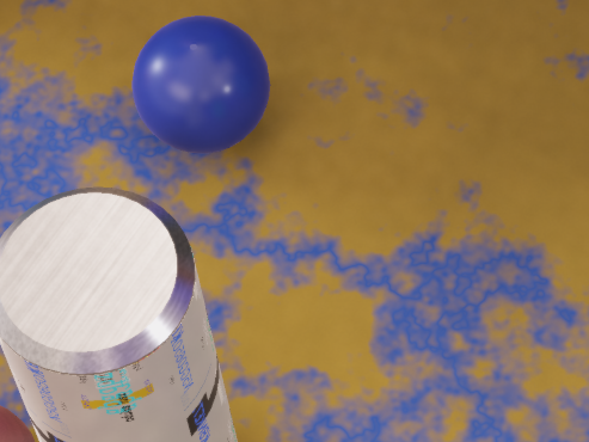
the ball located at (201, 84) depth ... 77.8 cm
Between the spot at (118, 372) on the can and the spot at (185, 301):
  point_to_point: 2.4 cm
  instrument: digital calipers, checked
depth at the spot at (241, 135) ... 78.9 cm
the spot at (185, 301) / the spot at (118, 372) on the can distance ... 2.4 cm
